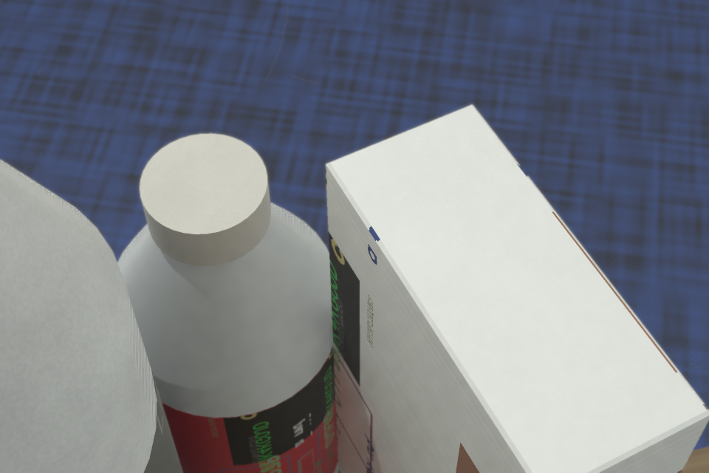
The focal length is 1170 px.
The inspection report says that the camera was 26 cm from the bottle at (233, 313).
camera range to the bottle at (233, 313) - 26 cm.
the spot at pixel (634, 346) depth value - 20.6 cm.
